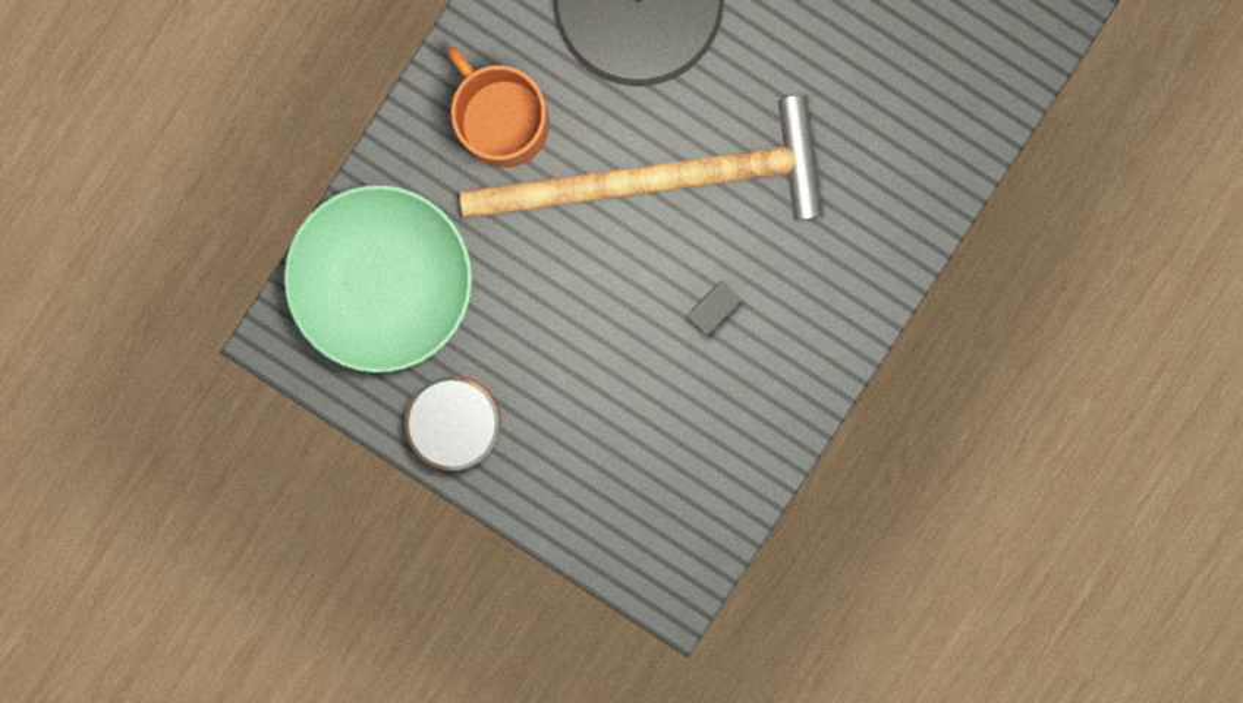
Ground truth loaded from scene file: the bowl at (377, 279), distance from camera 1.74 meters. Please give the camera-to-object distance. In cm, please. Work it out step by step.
Depth ~ 174.0 cm (given)
There's nothing to calculate: the depth is 174.0 cm.
